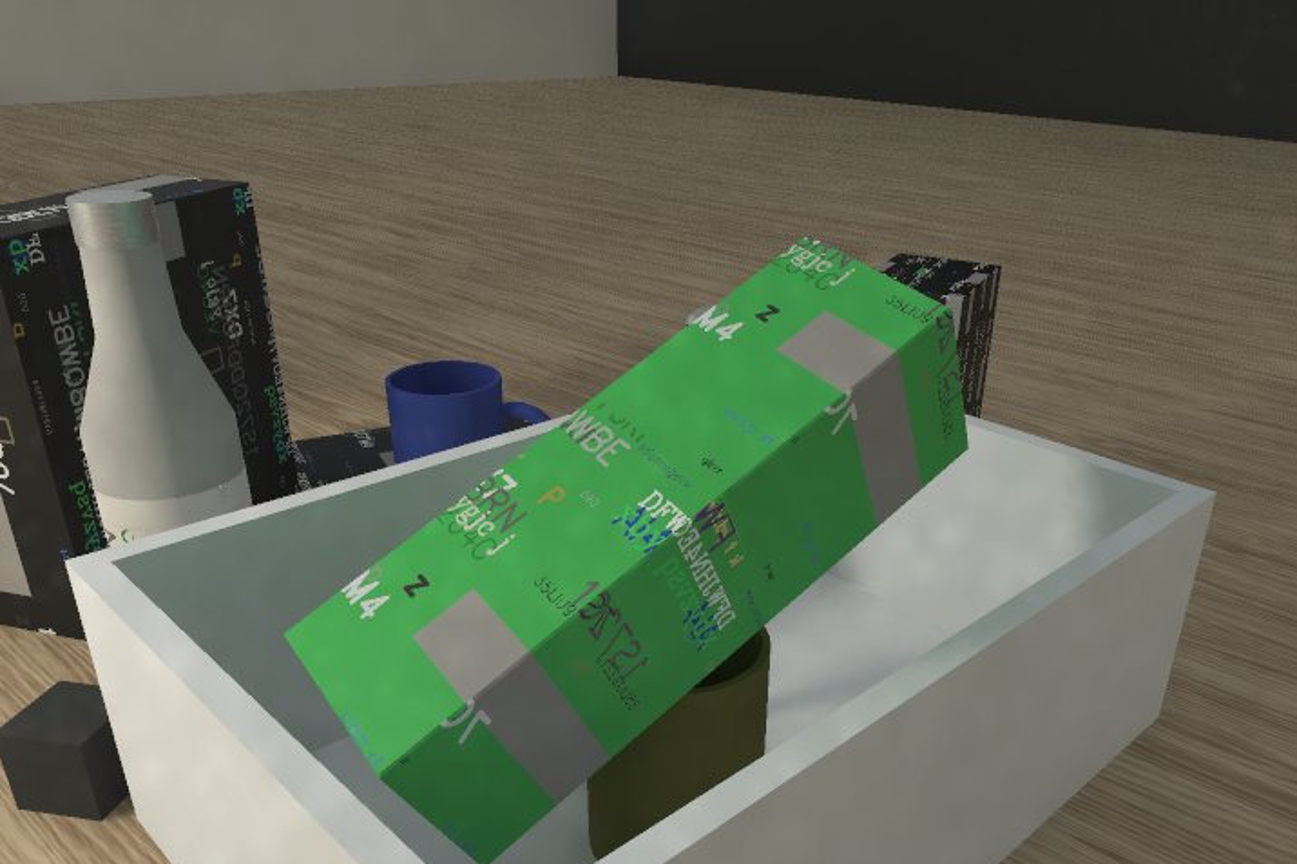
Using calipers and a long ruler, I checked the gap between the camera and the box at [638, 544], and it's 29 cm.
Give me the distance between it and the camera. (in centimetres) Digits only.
29
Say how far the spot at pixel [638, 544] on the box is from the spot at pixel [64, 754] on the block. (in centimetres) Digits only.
24.9
